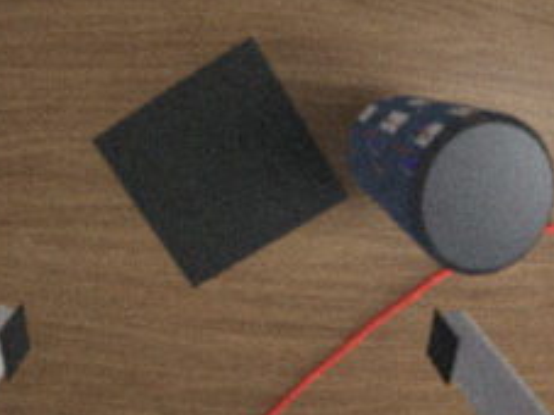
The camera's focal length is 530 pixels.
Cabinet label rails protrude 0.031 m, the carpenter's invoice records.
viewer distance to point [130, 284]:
0.318 m
